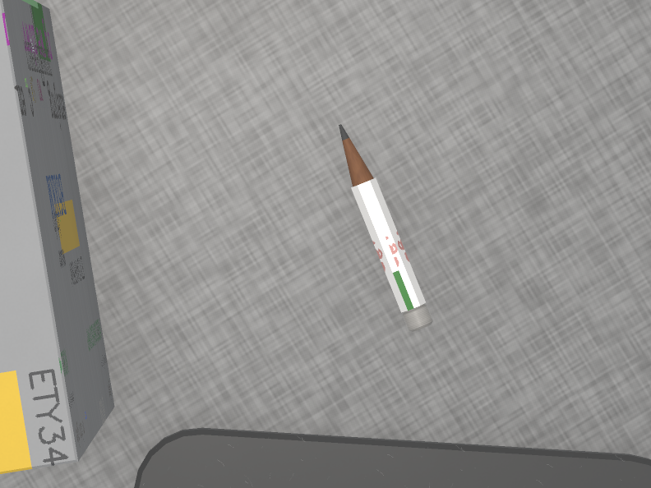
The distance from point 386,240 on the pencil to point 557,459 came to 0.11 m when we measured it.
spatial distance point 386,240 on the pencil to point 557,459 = 0.11 m
